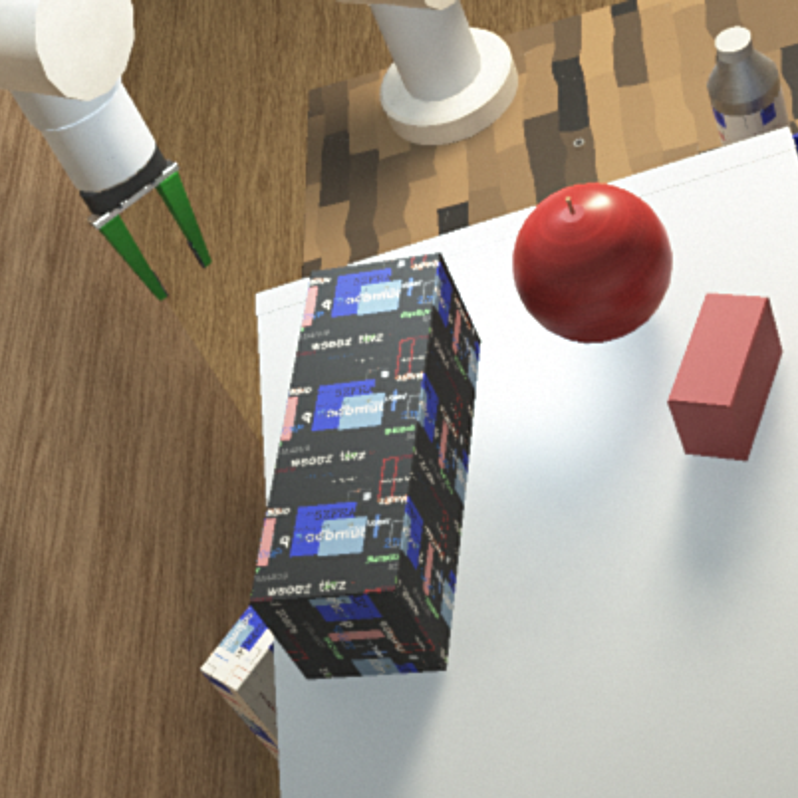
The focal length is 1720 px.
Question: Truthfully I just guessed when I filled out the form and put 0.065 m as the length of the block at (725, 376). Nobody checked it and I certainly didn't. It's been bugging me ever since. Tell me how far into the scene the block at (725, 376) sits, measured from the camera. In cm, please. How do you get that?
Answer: Real span ≈ 7.8 cm
Endpoints: (699, 455), (751, 297)
Apparent span = √((751 - 699)² + (455 - 297)²) = 166 px
Depth = focal length · real span / apparent span = 1720 · 7.8 / 166 = 80.8 cm
